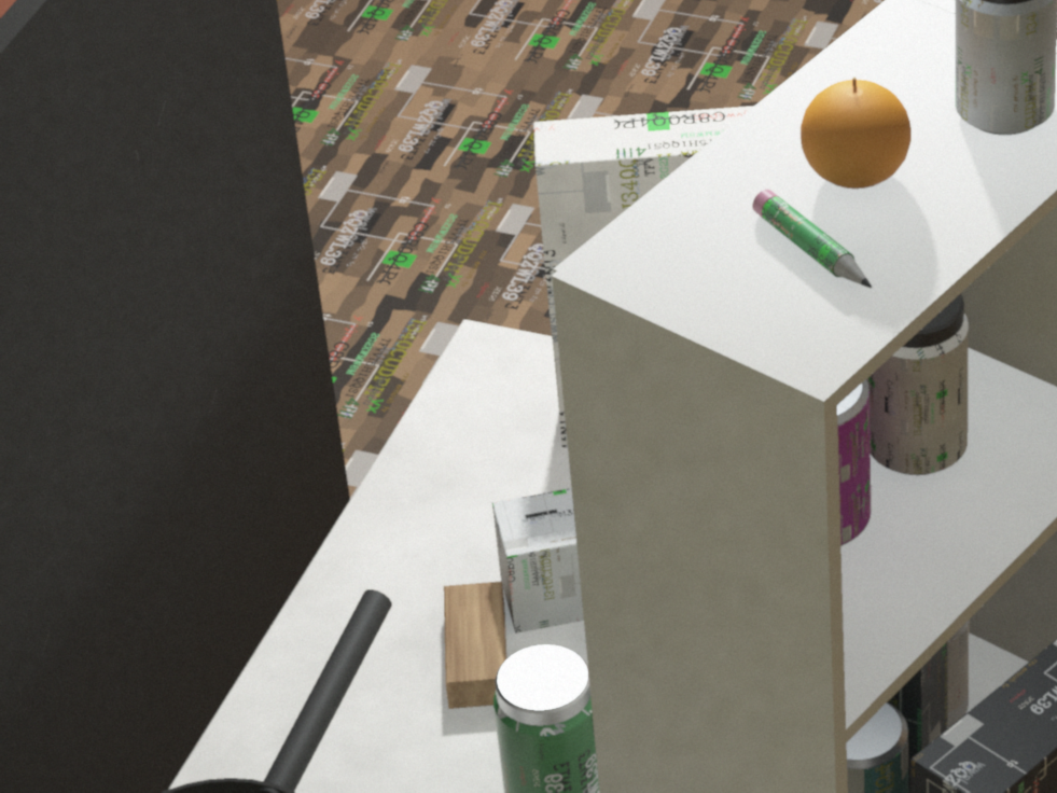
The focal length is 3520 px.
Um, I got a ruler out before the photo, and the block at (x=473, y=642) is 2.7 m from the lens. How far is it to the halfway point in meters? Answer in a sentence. That would be 1.35 m.
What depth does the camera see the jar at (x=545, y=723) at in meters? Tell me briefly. Depth: 2.46 m.
